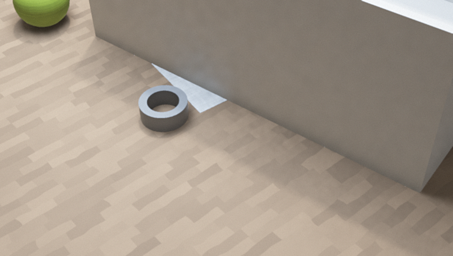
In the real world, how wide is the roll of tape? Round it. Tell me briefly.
Looks like 5 centimeters.
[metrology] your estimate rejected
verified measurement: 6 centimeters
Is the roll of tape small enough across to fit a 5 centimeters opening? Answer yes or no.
no
